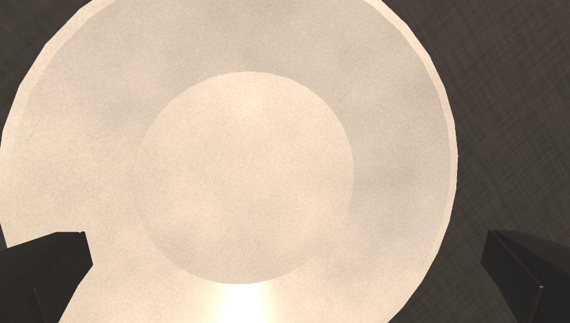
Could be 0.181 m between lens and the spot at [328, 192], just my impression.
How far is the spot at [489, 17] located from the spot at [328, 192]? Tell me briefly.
Looks like 0.097 m.
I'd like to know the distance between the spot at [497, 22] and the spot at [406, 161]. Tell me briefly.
Approximately 0.071 m.
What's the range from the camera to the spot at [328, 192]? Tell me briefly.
The depth is 0.148 m.
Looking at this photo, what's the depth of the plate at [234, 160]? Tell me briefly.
About 0.136 m.
